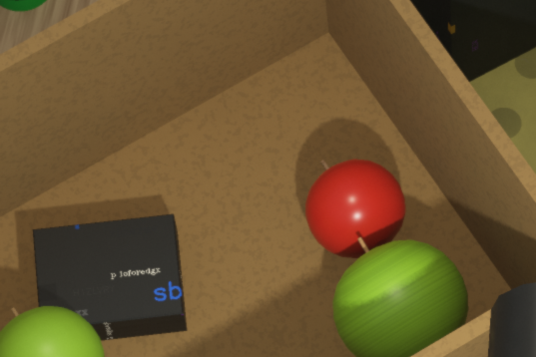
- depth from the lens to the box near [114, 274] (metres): 1.96
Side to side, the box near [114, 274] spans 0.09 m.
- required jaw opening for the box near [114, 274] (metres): 0.09
